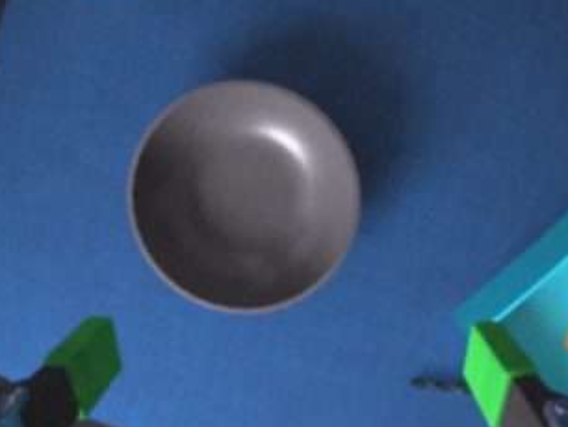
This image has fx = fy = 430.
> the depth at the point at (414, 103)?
approx. 9.3 inches
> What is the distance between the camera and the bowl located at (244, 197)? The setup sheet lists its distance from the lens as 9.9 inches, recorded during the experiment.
9.9 inches
